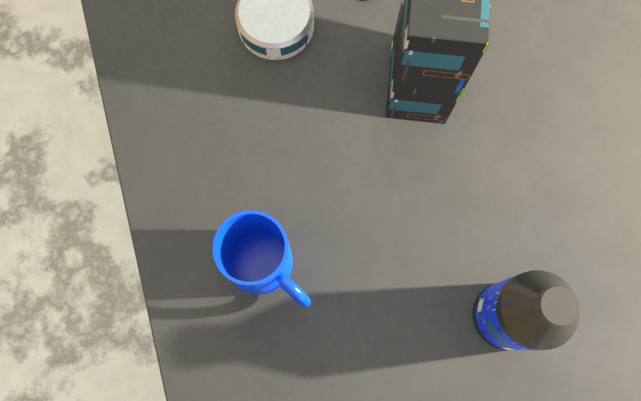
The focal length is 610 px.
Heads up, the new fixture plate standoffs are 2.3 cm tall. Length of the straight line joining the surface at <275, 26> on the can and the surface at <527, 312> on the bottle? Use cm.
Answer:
Looks like 38.4 cm.
